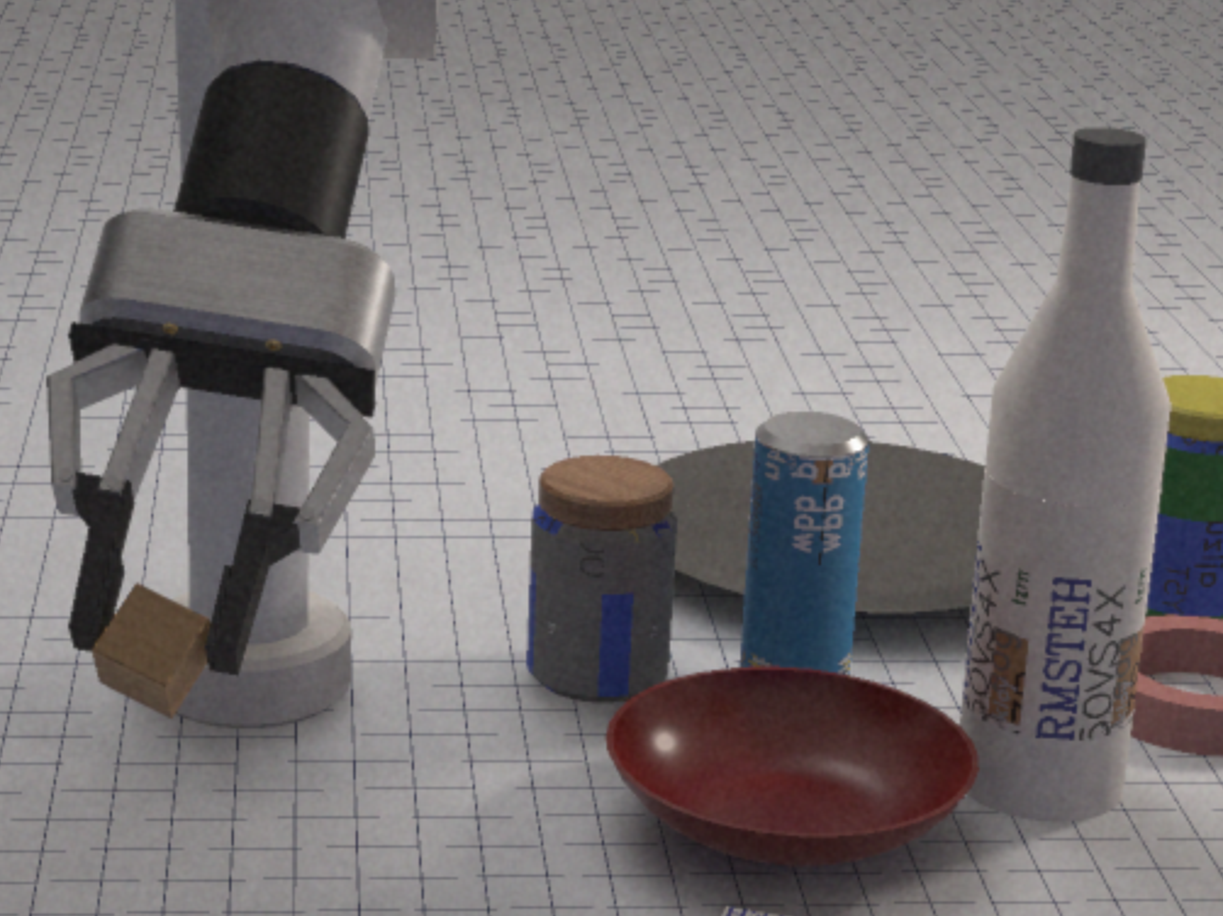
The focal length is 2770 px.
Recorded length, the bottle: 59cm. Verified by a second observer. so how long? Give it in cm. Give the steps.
Physical size ~ 59.0 cm (your figure)
No estimate is needed, so the answer is 59.0 cm.
